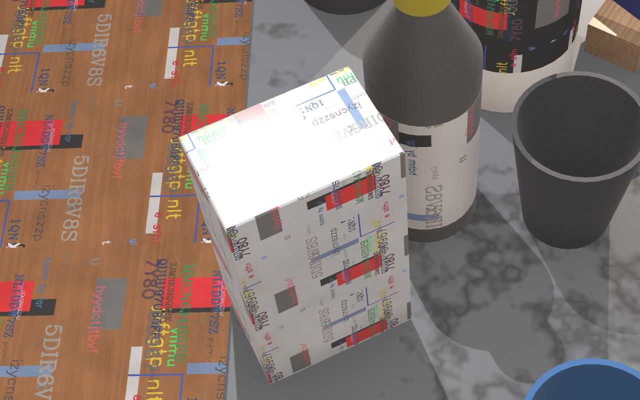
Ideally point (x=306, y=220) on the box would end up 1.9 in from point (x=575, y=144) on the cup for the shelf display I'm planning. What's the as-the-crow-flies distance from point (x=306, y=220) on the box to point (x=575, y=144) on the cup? 8.8 in
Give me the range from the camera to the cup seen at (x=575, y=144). 27.1 in
